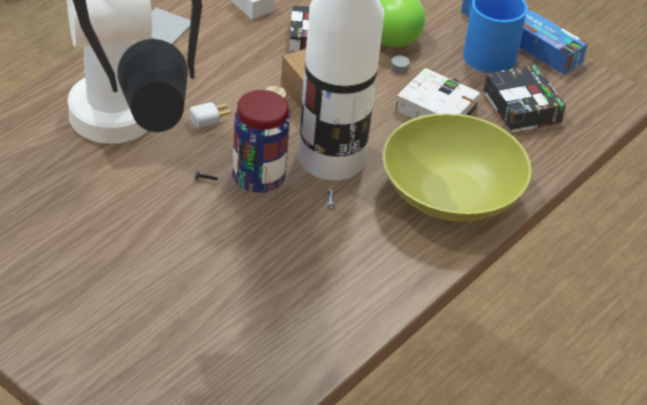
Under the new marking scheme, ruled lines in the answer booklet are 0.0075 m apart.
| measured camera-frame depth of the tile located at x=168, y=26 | 2 m |
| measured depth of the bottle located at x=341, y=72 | 1.68 m |
